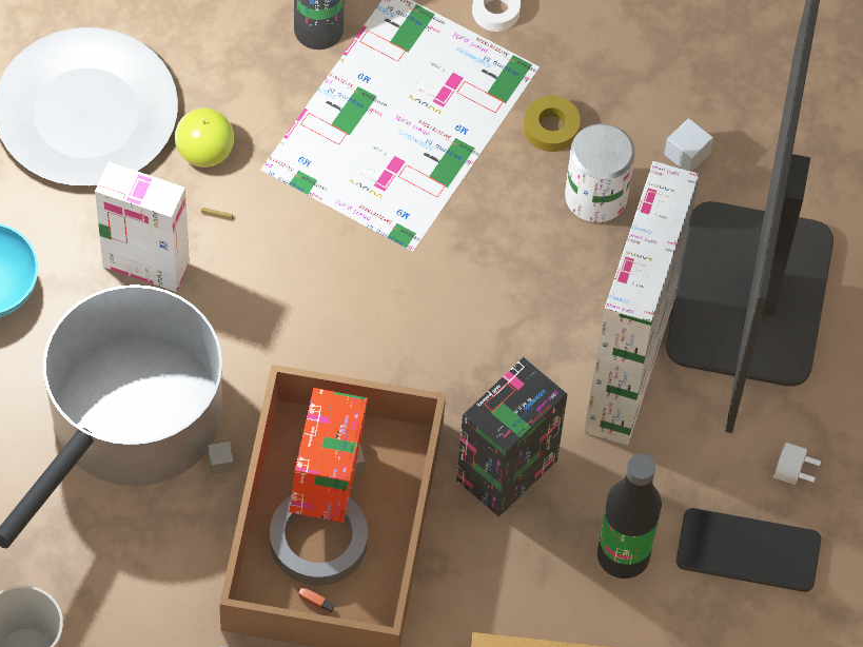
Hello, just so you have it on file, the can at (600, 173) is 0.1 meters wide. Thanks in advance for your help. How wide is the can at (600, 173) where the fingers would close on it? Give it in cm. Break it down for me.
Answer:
Physical size = 10.0 cm (given)
So the width is 10.0 cm.
